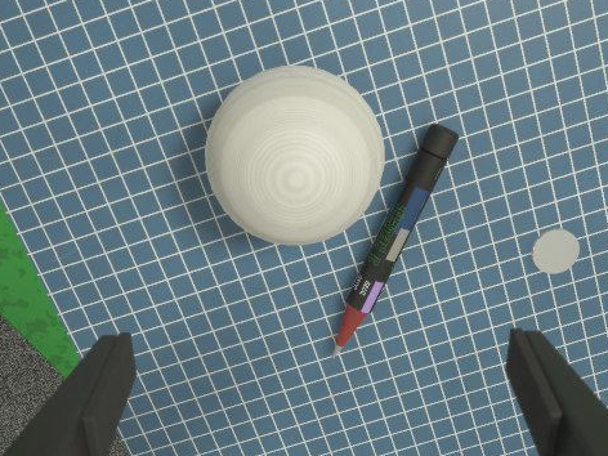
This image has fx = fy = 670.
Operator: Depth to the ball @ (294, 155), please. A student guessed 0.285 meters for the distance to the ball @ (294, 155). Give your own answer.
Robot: 0.219 meters.
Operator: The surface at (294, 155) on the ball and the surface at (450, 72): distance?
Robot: 0.094 meters.
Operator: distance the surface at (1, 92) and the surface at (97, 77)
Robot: 0.039 meters.
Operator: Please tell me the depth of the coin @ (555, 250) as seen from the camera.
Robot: 0.301 meters.
